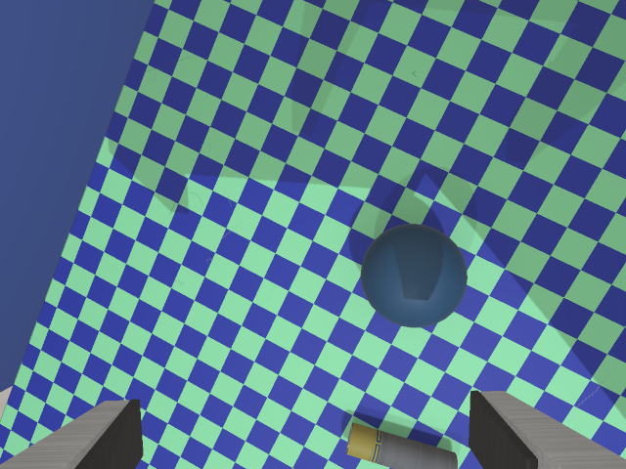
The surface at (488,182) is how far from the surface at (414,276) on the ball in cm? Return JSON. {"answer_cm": 6.5}
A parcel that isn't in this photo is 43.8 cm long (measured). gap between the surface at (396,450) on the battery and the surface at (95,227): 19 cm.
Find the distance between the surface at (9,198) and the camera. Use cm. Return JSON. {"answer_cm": 54.2}
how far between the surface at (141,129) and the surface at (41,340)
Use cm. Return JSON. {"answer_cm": 13.4}
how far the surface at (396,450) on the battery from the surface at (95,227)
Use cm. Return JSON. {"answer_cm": 19}
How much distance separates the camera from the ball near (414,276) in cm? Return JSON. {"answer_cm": 14.4}
